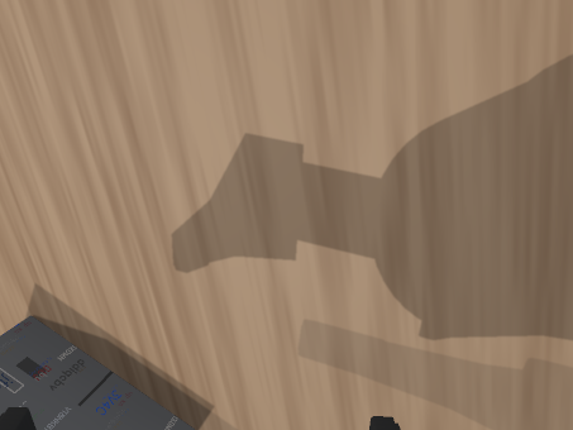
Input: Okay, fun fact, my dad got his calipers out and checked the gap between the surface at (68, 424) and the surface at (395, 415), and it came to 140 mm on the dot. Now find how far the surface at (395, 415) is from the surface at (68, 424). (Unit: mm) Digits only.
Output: 140
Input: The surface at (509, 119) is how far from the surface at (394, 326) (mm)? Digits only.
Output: 80
